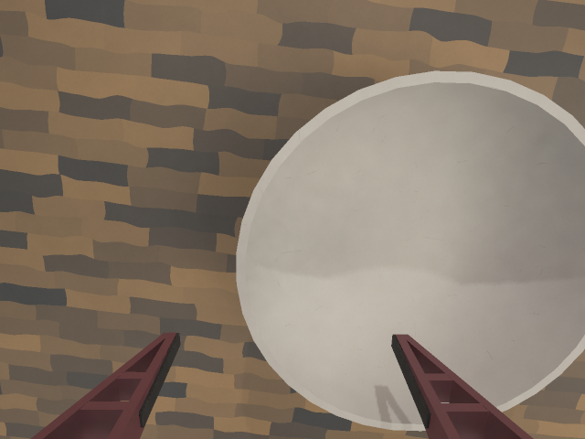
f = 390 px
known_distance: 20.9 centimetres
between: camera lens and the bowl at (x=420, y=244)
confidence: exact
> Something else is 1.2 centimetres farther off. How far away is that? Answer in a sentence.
Going by the figure you gave, it's 22.1 centimetres.
